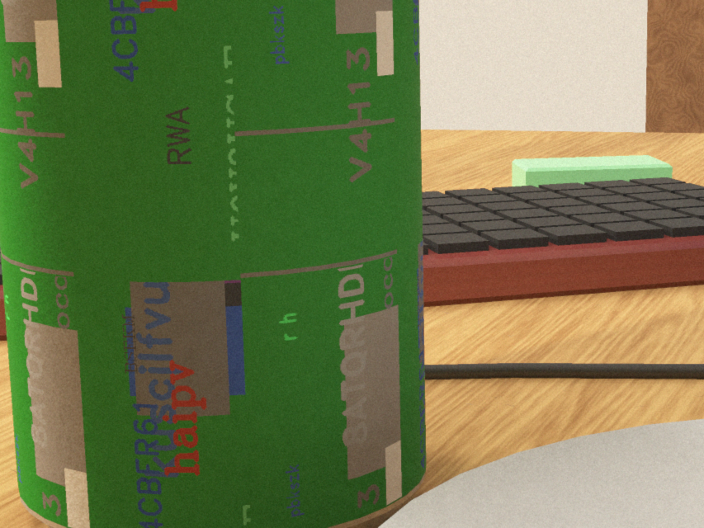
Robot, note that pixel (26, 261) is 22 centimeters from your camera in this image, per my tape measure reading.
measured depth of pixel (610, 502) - 20.8 centimeters
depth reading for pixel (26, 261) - 22 centimeters
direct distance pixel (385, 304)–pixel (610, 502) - 4.7 centimeters
